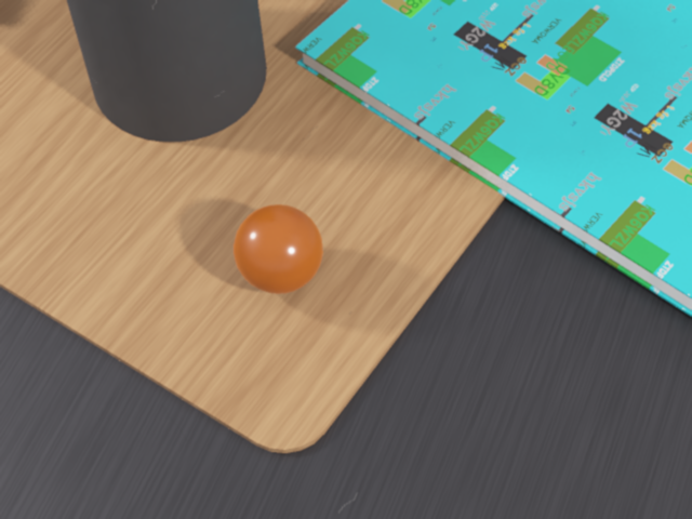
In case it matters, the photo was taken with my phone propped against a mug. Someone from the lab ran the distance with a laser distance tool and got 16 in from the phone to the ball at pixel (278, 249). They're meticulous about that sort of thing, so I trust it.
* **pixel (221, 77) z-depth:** 17 in.
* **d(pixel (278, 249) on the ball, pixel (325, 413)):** 2 in.
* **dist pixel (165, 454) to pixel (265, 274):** 2 in.
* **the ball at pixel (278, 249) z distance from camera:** 16 in.
